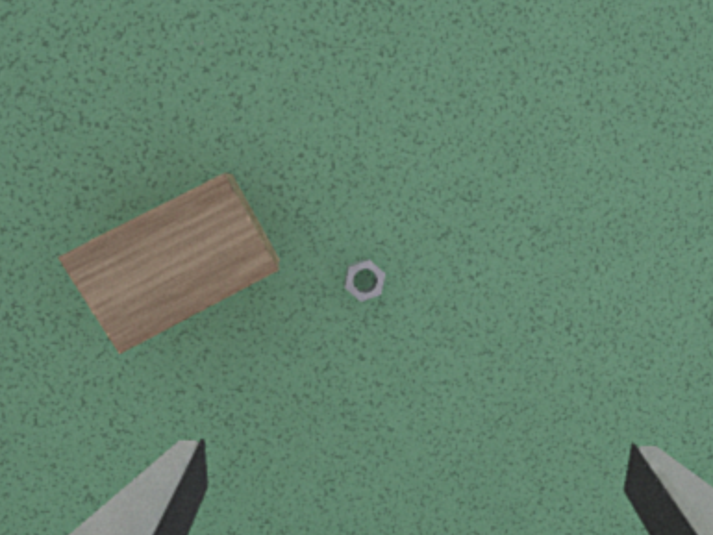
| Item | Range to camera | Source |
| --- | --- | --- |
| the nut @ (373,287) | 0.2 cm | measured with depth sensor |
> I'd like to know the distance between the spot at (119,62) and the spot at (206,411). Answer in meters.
0.12 m.
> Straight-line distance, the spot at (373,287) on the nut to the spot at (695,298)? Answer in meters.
0.133 m.
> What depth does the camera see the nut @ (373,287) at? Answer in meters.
I think there's been a mix-up: it looks like 0.203 m, not 0.2 cm.
